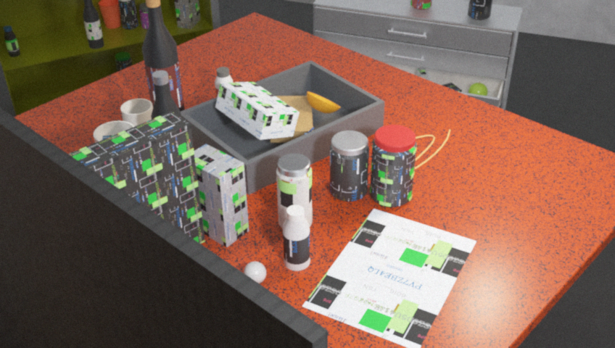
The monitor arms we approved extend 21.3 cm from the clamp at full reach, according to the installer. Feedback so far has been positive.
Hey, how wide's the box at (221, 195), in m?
0.08 metres
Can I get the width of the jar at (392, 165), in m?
0.08 metres
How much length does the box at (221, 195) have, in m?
0.18 metres
